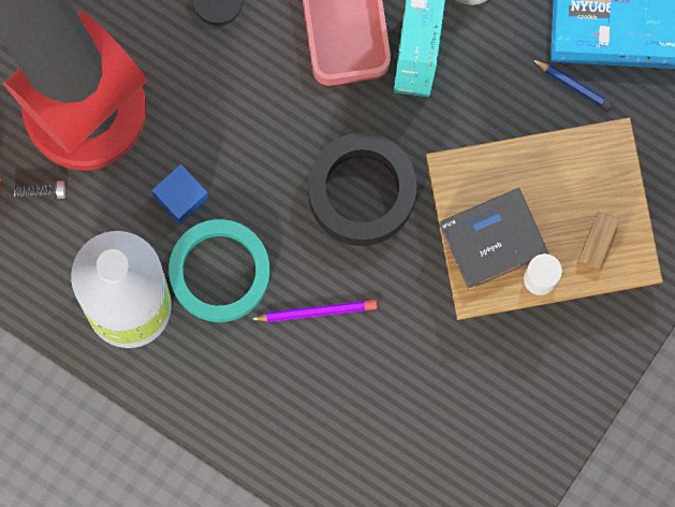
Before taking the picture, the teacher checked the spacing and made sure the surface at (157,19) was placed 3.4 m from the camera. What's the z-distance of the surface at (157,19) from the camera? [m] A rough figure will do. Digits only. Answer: 3.4
